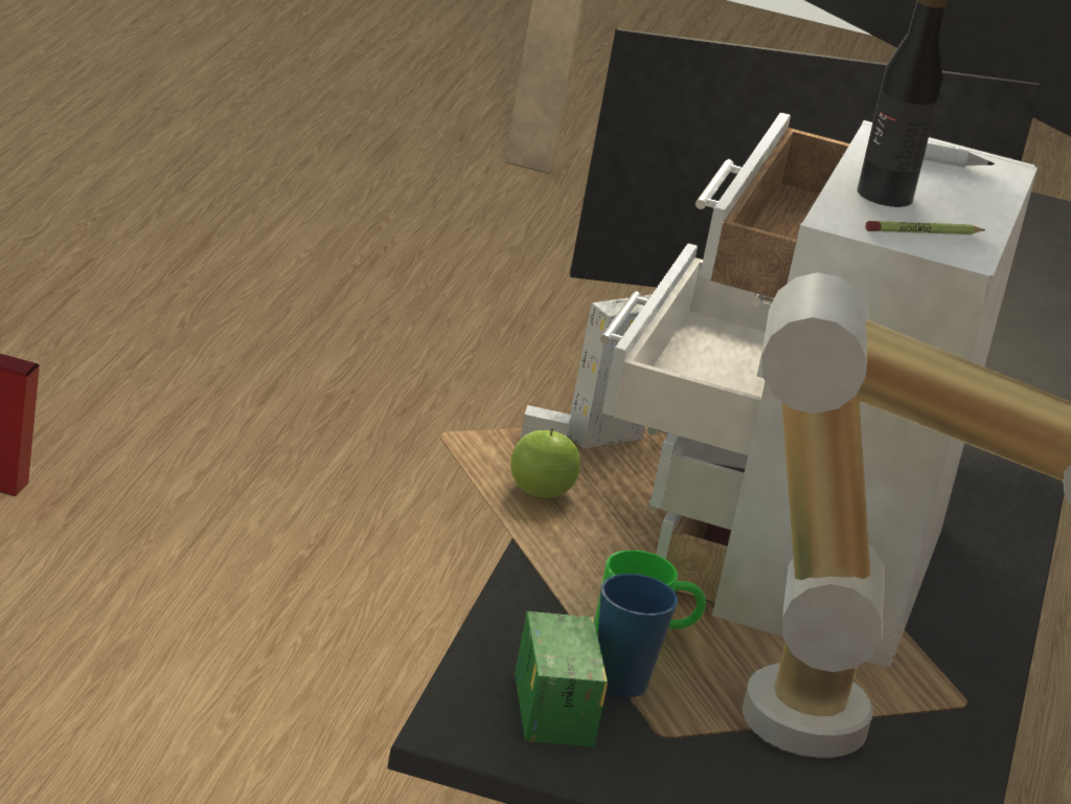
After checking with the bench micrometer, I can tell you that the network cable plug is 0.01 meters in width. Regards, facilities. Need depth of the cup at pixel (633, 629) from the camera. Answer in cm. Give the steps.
True span: about 6.7 cm
Opposite edges: (598, 633), (664, 638)
Span in the image = sqrt((664 - 598)^2 + (638 - 633)^2) = 66 px
Focal length: about 2790 px
Distance from the camera = focal length * true span / span in the image = 2790 * 6.7 / 66 = 283.2 cm
